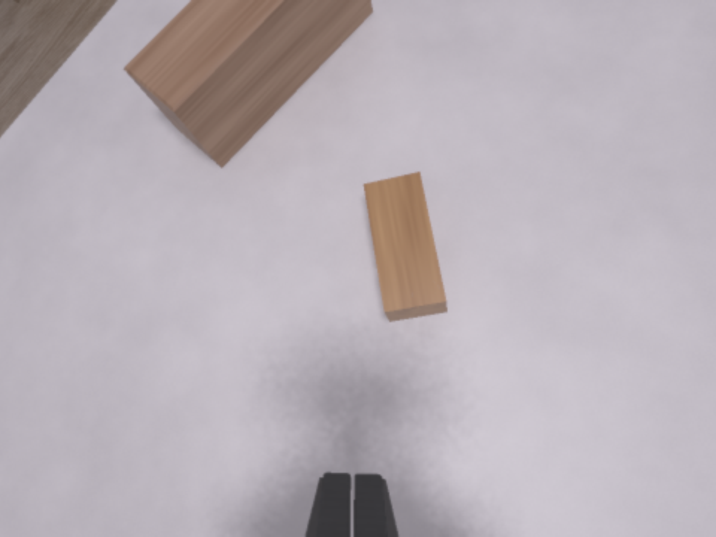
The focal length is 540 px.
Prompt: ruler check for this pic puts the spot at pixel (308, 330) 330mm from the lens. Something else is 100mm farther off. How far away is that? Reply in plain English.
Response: Going by the figure you gave, it's 430mm.

